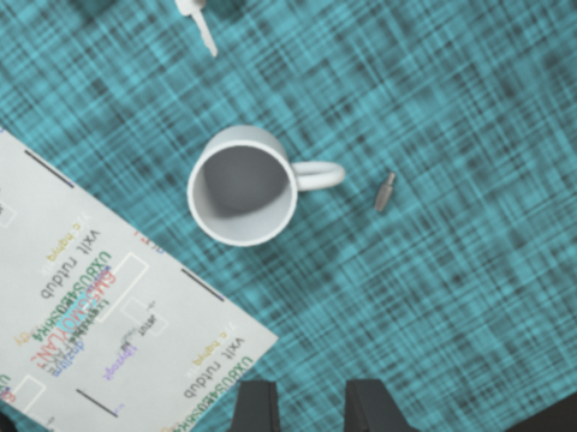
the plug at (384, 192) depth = 39.9 centimetres.
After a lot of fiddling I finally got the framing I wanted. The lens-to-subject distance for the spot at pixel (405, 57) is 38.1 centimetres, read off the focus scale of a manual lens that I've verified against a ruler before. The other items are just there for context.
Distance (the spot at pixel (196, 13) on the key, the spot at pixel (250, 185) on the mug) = 13.2 centimetres.
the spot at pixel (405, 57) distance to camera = 38.1 centimetres.
